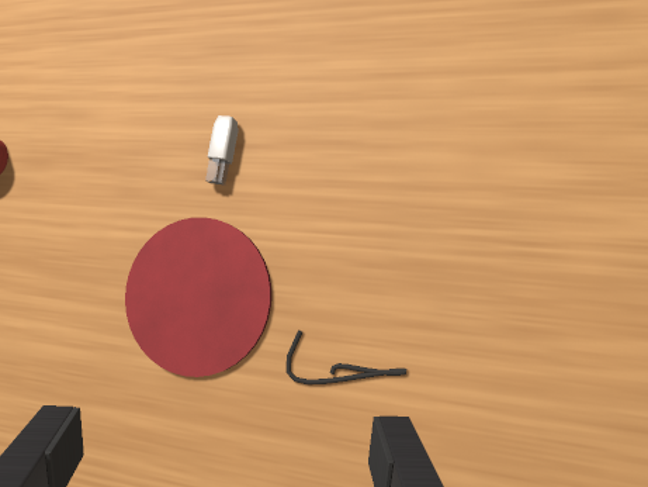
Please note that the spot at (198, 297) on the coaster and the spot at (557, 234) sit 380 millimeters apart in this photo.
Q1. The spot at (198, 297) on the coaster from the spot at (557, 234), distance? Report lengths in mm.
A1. The stated value is 380 millimeters.

